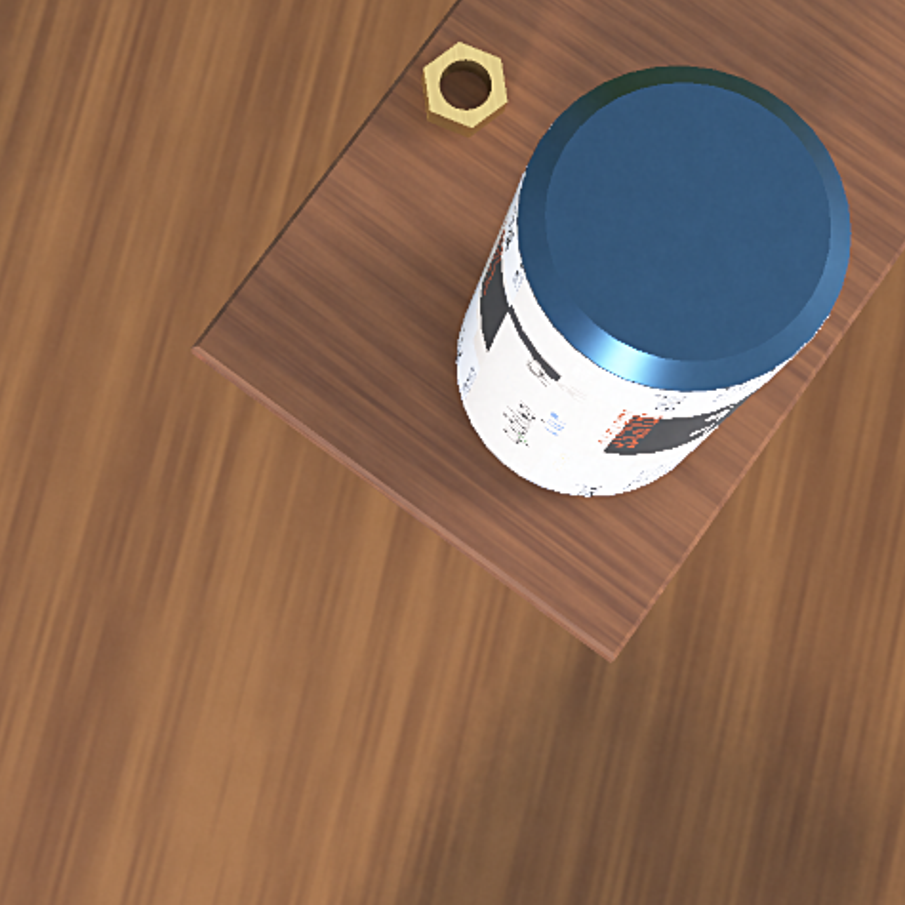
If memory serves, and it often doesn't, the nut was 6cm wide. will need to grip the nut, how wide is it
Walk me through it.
Distance ≈ 57.5 cm
Edge pixels: (424, 74), (505, 106)
Size in pixels = √((505 − 424)² + (106 − 74)²) = 87 px
Focal length ≈ 2800 px
True size = distance × size in pixels / focal length = 57.5 × 87 / 2800 = 1.8 cm
